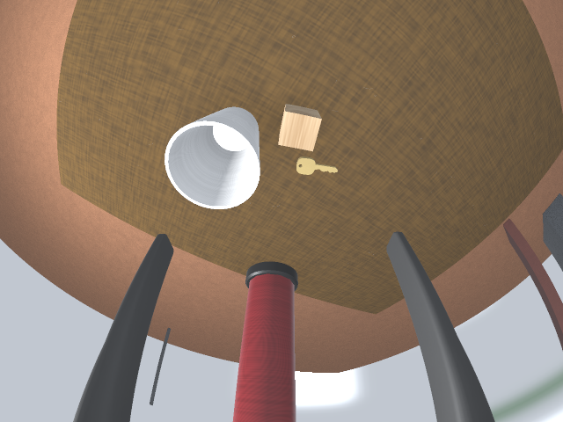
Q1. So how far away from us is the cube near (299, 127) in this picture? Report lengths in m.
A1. 0.18 m from the camera.

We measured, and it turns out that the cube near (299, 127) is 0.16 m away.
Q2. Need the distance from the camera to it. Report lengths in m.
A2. 0.16 m from the camera.

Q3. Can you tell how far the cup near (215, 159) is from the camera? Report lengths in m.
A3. 0.184 m from the camera.

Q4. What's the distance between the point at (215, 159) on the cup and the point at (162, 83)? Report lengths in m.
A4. I get 0.091 m.

